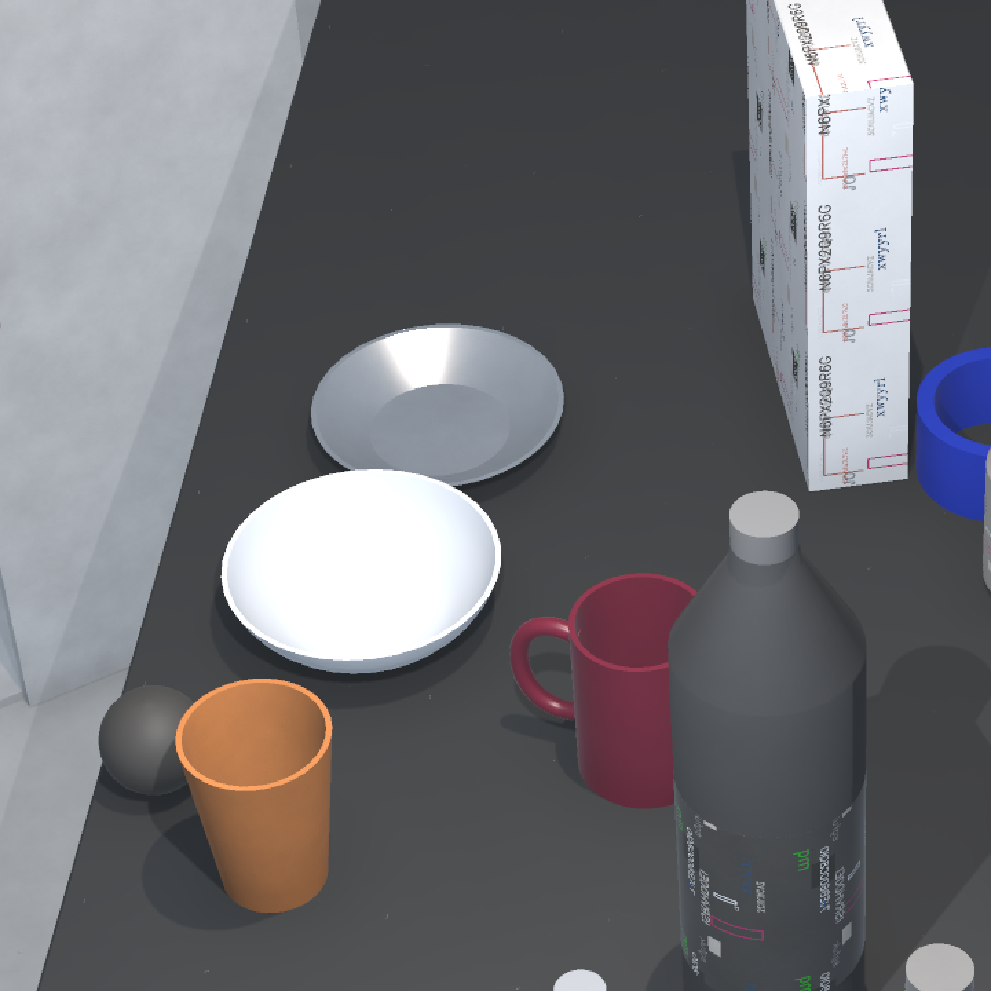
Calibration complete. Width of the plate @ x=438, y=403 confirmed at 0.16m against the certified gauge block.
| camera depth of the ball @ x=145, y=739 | 2.07m. |
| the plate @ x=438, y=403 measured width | 0.16m. |
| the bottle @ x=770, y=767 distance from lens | 1.78m. |
